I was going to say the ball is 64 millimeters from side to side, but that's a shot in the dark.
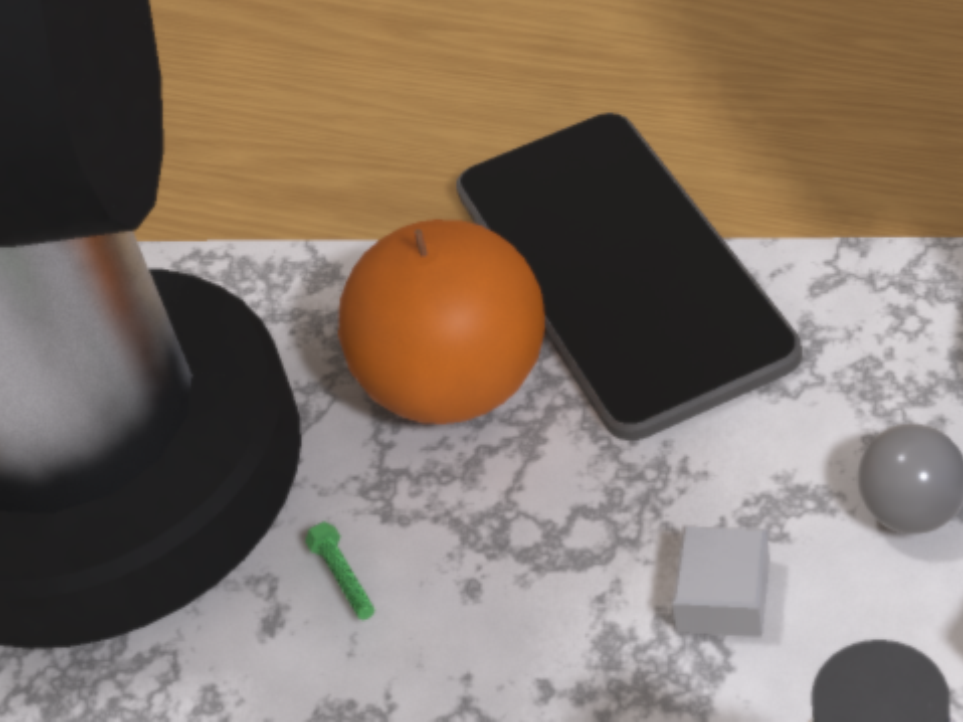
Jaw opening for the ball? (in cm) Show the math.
Depth: about 58.8 cm
Edges: (873, 439), (951, 517)
Span in pixels = sqrt((951 - 873)^2 + (517 - 439)^2) = 110 px
Focal length: about 1930 px
Real span = depth * span in pixels / focal length = 58.8 * 110 / 1930 = 3.4 cm
